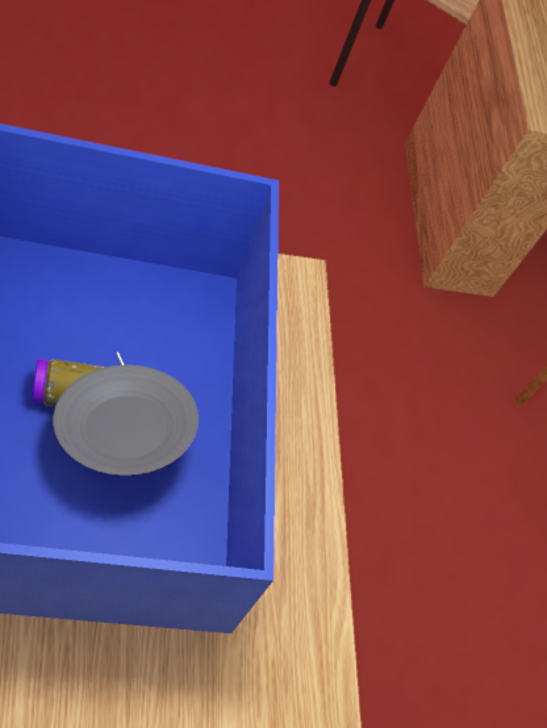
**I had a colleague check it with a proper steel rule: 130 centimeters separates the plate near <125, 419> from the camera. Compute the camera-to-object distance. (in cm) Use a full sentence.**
Along the camera's viewing axis, the plate near <125, 419> is 130 centimeters out.

